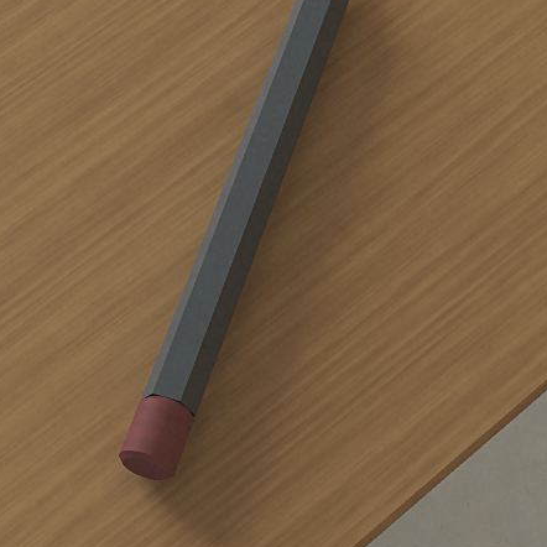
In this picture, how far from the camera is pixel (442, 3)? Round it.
38 cm
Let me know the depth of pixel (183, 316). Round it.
33 cm
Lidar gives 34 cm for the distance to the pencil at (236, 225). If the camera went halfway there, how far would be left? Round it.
17 cm
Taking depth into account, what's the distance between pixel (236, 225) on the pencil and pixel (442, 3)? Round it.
7 cm
